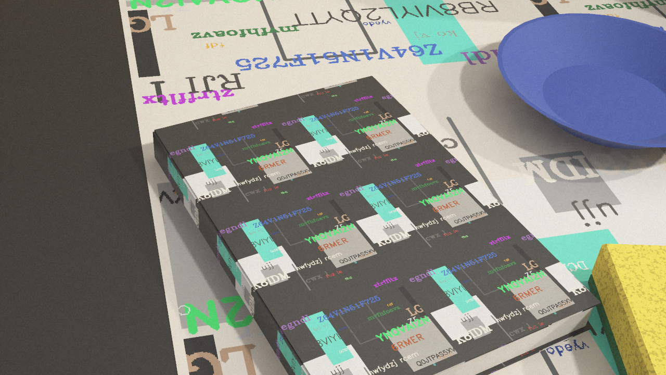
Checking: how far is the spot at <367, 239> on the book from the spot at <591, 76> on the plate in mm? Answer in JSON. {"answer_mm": 238}
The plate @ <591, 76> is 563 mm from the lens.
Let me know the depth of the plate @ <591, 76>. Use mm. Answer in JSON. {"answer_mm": 563}
